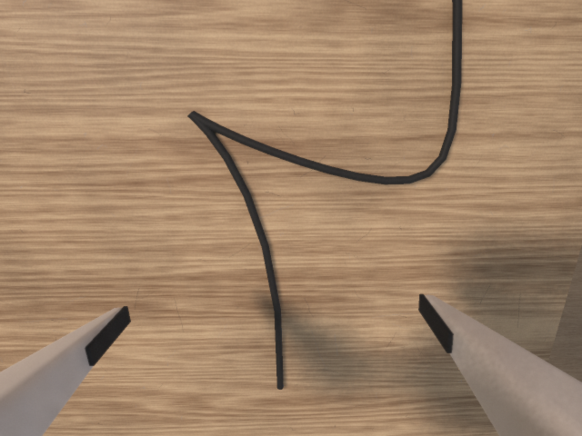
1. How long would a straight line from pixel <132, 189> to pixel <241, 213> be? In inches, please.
2 inches
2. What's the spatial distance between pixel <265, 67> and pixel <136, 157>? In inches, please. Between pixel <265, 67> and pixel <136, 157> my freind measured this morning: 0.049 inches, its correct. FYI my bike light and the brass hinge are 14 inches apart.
That 0.049 inches doesn't fit this picture. I'd estimate 2.7 inches.
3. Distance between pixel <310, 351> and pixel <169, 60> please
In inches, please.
6.3 inches
